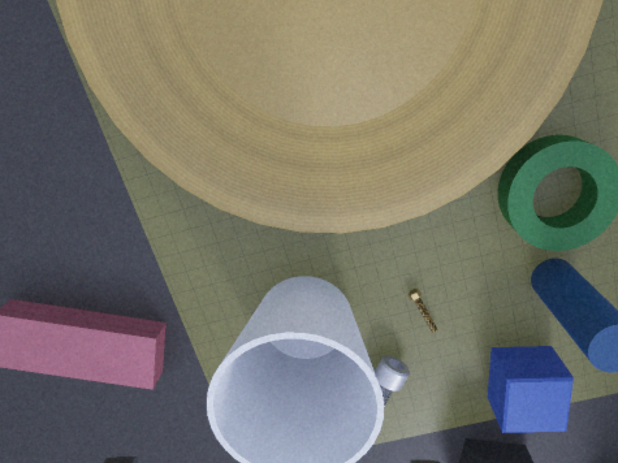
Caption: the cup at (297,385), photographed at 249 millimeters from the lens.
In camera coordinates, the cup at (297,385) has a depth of 249 millimeters.
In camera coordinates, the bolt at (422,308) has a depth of 254 millimeters.
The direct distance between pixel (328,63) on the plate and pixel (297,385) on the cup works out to 140 millimeters.
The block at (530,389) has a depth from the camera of 236 millimeters.
